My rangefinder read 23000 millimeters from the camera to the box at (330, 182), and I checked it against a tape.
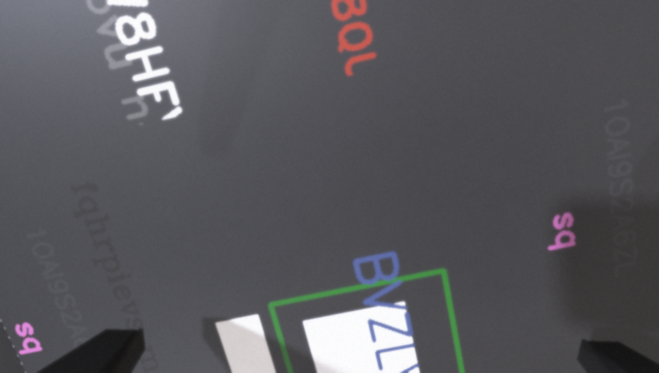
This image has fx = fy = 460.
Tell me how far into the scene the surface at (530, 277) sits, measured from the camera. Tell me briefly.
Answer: Roughly 131 millimeters from the viewpoint.
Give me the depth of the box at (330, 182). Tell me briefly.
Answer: 23000 millimeters can't be right. It looks like about 125 millimeters.
